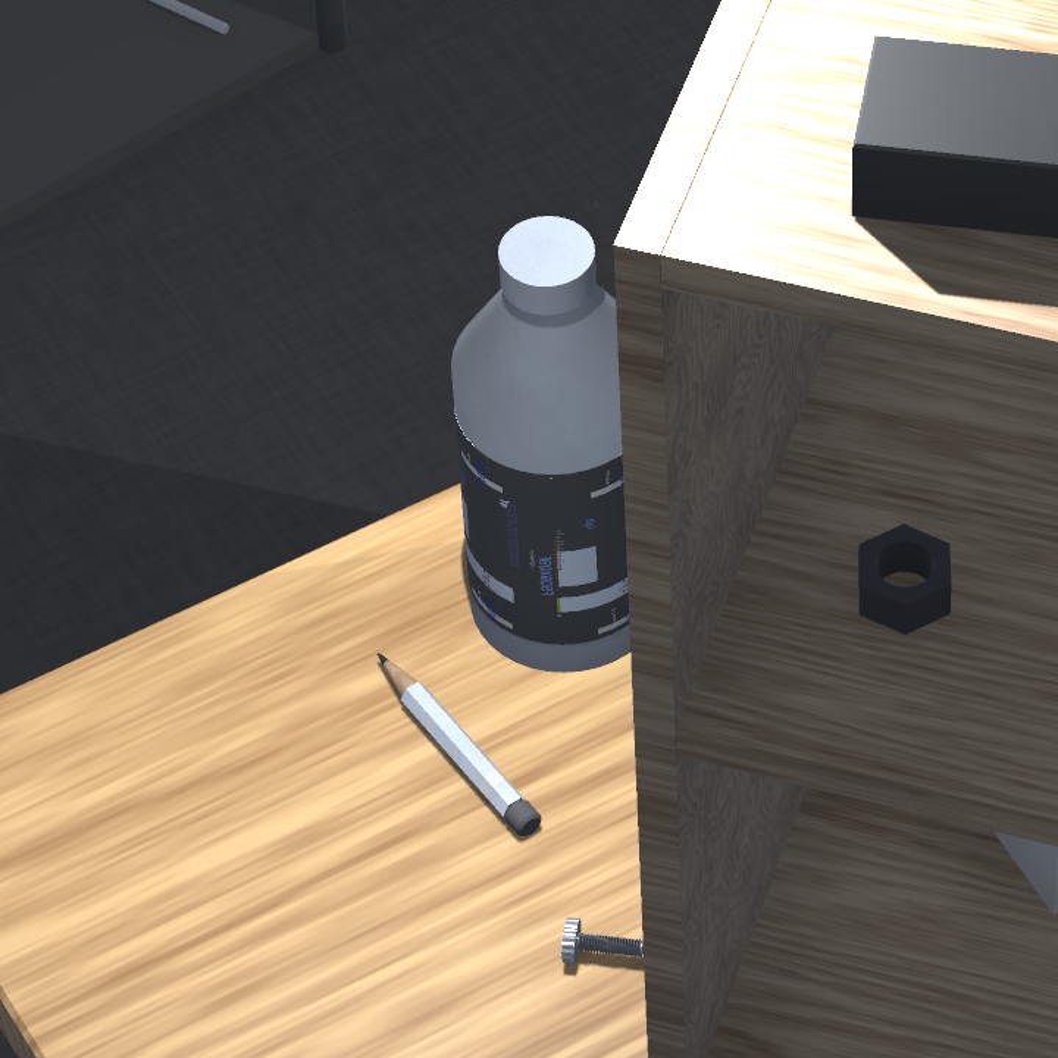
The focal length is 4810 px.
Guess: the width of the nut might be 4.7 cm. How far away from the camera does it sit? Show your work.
Real size: about 2.5 cm
Edges: (858, 579), (949, 579)
Size in pixels = 949 - 858 = 91 px
Depth = focal length * real size / size in pixels = 4810 * 2.5 / 91 = 132.1 cm
